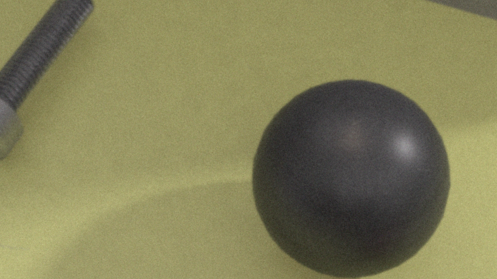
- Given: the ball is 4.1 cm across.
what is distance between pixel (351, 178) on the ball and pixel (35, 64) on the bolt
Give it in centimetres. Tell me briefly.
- Pixel (351, 178) on the ball and pixel (35, 64) on the bolt are 9.3 cm apart.
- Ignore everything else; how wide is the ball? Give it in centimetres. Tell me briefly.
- The ball measures 4.1 cm across.
